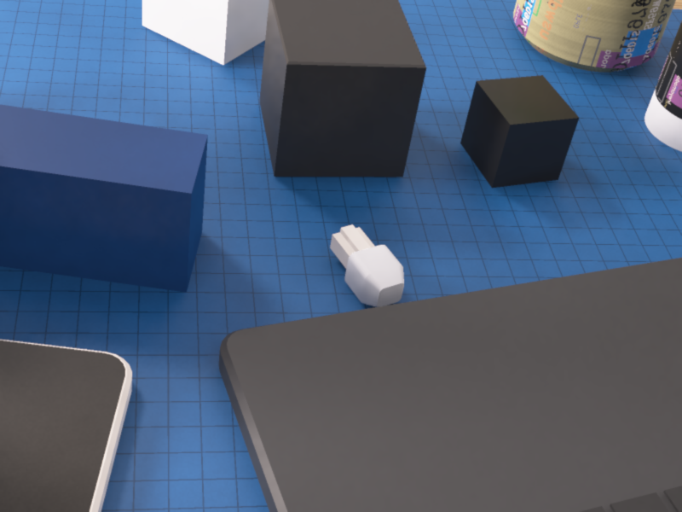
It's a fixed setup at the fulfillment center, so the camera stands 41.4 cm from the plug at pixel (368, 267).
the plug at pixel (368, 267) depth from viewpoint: 41.4 cm
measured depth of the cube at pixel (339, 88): 44.9 cm
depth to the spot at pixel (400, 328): 39.5 cm
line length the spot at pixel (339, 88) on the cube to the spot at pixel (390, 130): 3.4 cm
